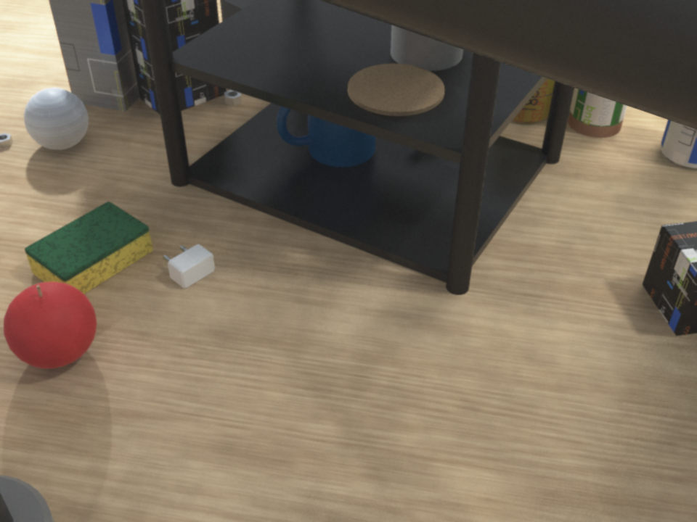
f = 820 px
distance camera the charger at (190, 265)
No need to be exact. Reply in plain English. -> It's 74 cm away.
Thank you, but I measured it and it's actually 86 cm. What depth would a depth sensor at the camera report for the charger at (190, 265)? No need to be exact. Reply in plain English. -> You said it's 86 cm.
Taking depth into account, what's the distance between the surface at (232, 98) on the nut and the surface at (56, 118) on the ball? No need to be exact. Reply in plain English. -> I get 24 cm.
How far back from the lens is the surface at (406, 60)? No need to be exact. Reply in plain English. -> 89 cm from the camera.
